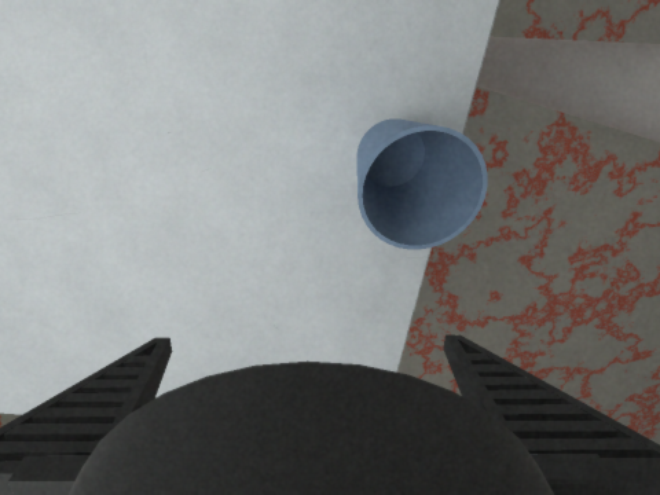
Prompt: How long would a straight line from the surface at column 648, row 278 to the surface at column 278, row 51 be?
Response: About 134.7 centimeters

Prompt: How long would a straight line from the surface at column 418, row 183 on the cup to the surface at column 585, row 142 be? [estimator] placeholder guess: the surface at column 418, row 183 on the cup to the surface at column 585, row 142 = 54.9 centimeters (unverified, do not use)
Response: About 94 centimeters

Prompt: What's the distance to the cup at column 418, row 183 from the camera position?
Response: About 35.9 centimeters

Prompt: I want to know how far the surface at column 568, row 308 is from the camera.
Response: About 132.2 centimeters

